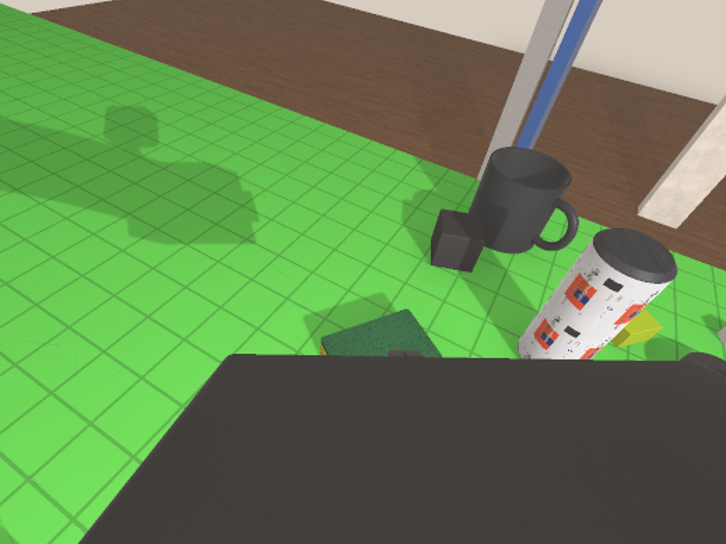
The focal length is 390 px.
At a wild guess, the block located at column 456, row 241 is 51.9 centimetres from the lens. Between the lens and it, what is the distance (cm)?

39.7 centimetres or so.

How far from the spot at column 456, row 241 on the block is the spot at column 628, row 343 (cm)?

It comes to 19 centimetres.

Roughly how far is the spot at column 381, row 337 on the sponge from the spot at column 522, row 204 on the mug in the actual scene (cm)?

It comes to 21.7 centimetres.

